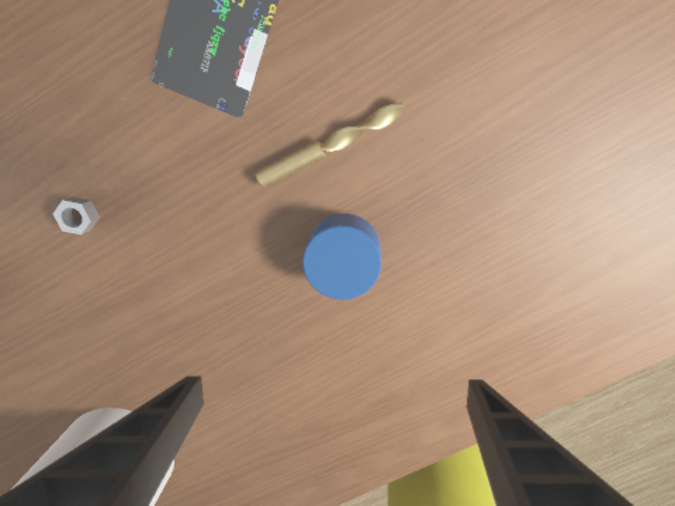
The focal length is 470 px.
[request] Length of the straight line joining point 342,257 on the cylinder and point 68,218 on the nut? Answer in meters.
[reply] 0.17 meters.
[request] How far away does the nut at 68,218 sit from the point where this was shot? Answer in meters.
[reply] 0.301 meters.
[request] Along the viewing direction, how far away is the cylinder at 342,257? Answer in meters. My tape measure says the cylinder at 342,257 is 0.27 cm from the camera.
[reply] It looks closer to 0.267 meters, so I'd double-check that 0.27 cm.
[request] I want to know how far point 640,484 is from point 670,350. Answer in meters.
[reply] 1.537 meters.
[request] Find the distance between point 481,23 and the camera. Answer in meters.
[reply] 0.252 meters.
